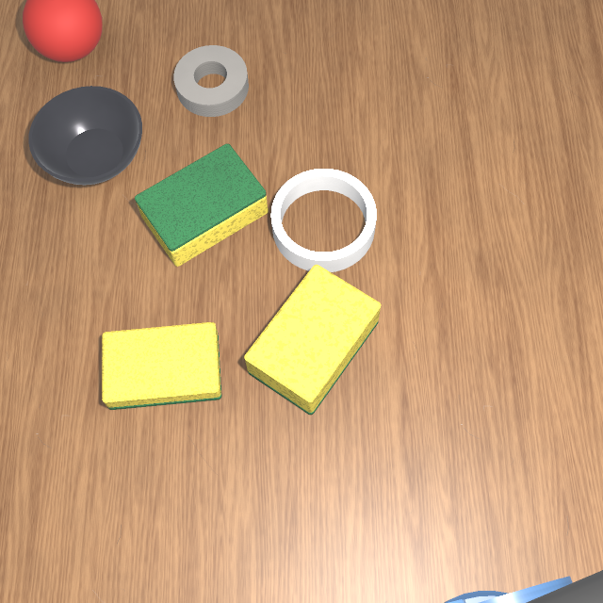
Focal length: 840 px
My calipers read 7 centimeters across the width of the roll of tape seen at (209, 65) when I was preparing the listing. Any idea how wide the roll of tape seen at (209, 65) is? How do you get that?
Actual span = 7.0 cm (given)
Answer: 7.0 cm
